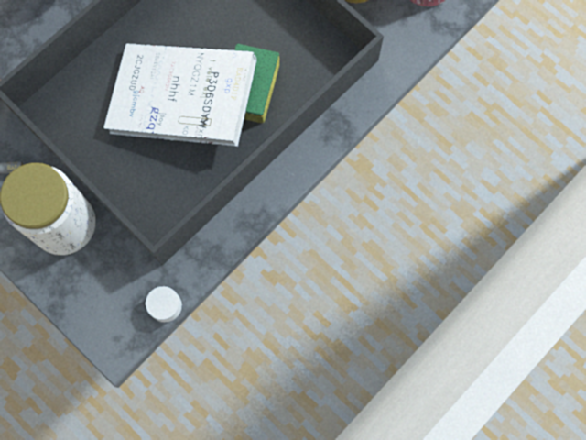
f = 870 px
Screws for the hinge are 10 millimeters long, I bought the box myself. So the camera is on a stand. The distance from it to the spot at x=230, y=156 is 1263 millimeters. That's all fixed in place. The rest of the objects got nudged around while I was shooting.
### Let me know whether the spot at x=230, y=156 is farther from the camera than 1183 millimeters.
yes

